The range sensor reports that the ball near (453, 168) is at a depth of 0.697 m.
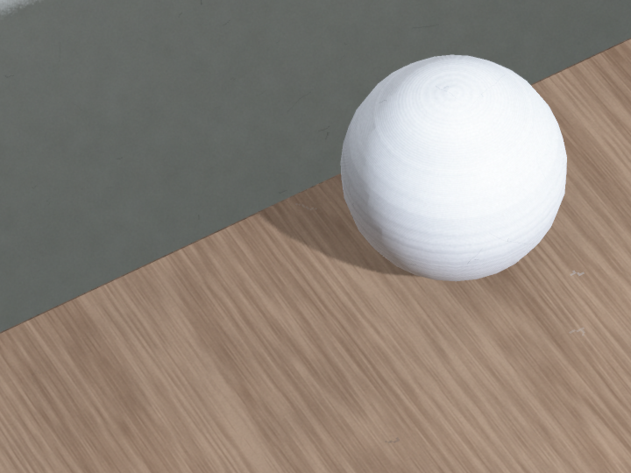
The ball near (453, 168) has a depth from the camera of 0.697 m.
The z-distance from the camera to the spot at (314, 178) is 1.183 m.
